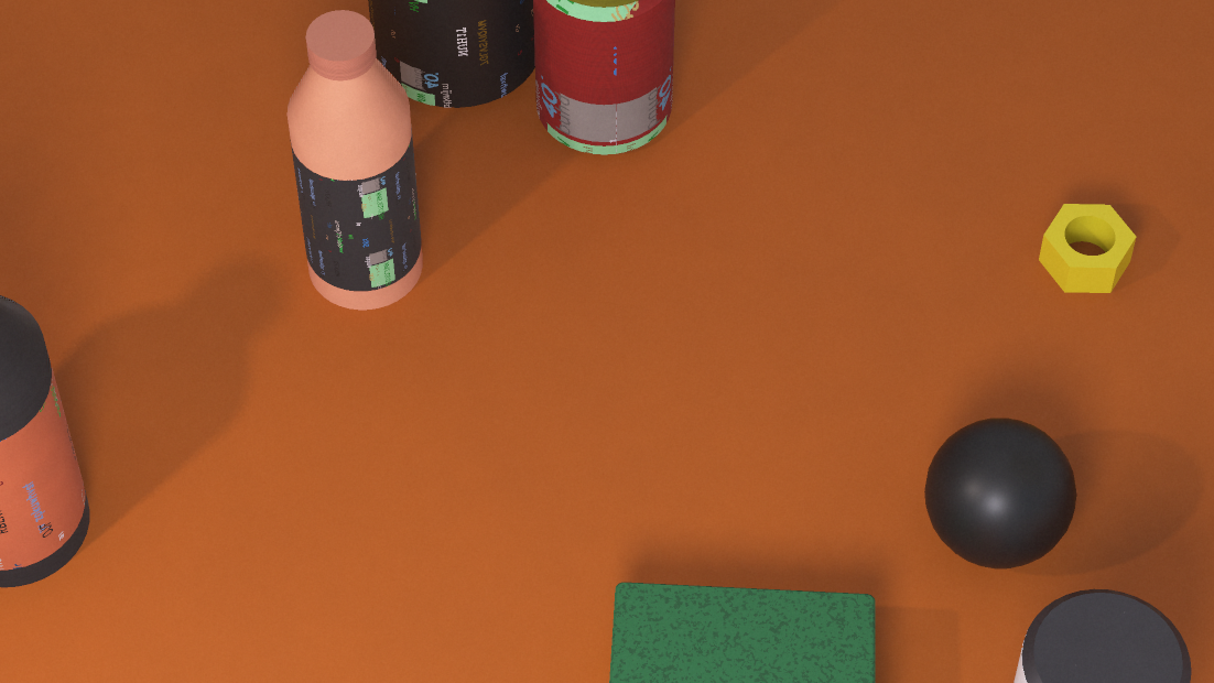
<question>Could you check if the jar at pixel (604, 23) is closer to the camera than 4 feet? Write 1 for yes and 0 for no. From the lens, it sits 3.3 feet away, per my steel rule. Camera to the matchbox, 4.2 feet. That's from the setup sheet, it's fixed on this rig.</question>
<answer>1.</answer>
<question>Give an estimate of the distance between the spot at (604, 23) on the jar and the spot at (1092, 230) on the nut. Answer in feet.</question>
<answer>0.6 feet.</answer>
